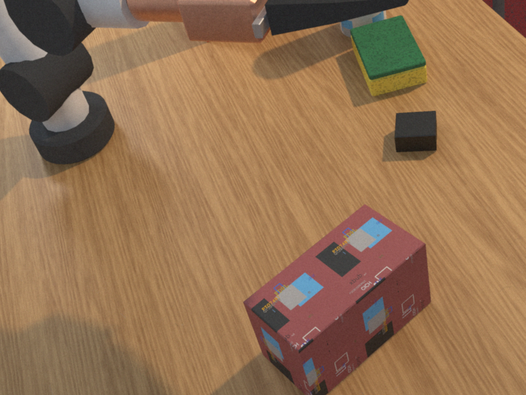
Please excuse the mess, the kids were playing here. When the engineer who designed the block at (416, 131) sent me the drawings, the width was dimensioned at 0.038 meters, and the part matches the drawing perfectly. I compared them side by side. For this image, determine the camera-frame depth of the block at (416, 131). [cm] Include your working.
Actual size = 3.8 cm (from the question)
Edge pixels: (395, 132), (436, 130)
Size in the image = sqrt((436 - 395)^2 + (132 - 130)^2) = 41 px
Focal length: about 790 px
Depth = focal length * actual size / size in the image = 790 * 3.8 / 41 = 73.2 cm
